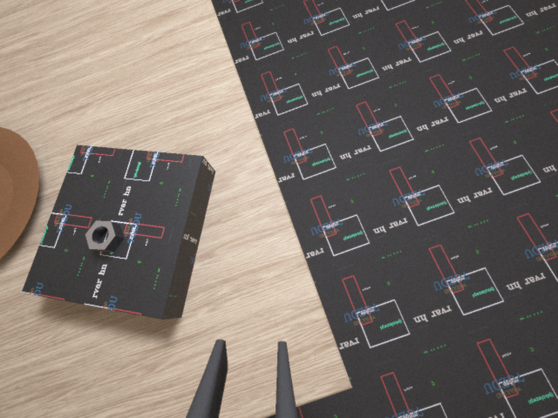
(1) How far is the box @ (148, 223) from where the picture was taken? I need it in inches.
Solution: 14.1
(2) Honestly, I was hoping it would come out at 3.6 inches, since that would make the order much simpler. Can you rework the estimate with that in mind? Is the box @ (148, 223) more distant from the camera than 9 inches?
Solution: yes
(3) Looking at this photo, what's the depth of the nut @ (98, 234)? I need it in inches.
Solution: 14
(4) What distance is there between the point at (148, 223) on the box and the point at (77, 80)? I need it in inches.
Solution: 12.8
